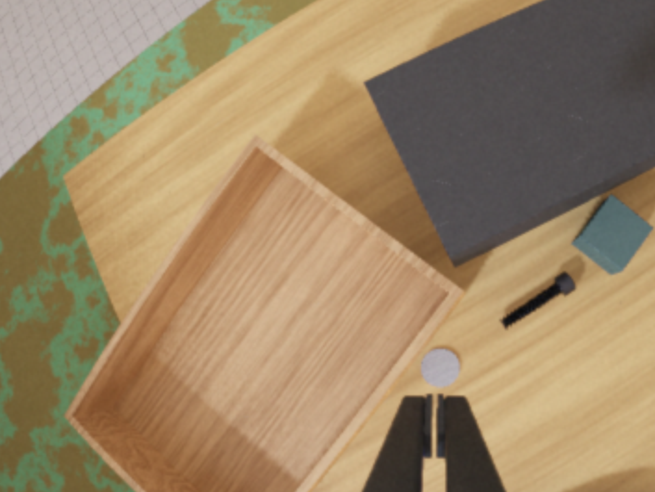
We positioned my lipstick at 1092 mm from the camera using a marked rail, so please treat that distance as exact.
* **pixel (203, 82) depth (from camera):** 383 mm
